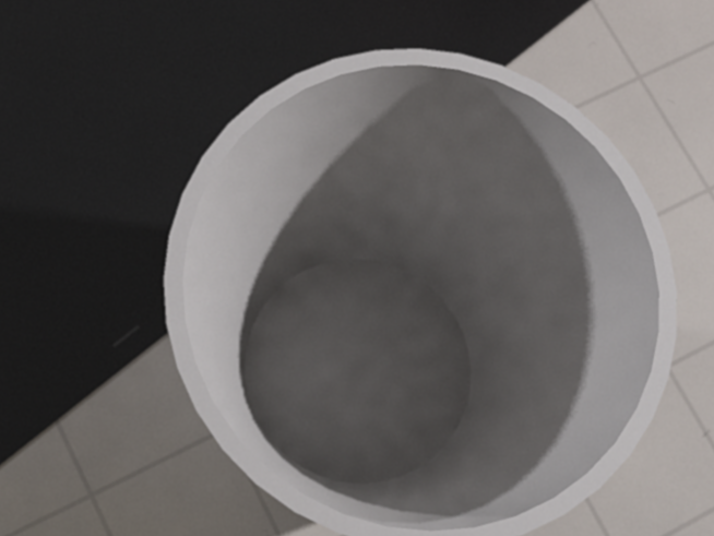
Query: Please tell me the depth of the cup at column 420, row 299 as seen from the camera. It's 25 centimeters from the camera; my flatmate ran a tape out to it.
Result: 25 centimeters
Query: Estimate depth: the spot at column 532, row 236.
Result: Around 21 centimeters
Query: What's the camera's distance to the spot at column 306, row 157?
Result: Around 20 centimeters
